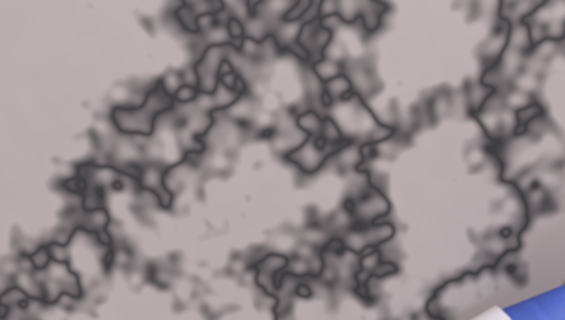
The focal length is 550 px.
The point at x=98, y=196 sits 11.5 centimeters from the camera.
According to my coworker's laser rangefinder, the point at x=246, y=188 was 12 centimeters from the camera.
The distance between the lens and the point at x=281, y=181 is 12 centimeters.
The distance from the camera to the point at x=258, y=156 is 11.9 centimeters.
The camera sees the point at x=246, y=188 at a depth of 12 centimeters.
